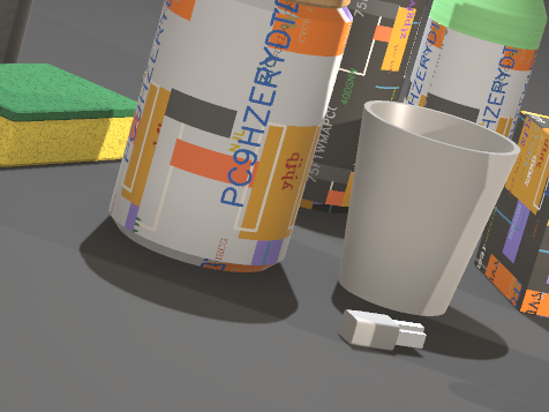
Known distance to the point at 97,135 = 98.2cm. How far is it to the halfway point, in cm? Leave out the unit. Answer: 49.1
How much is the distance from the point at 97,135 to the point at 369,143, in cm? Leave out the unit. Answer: 14.2
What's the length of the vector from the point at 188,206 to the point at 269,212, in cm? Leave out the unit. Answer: 3.1
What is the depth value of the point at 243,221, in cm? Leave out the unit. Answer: 87.5
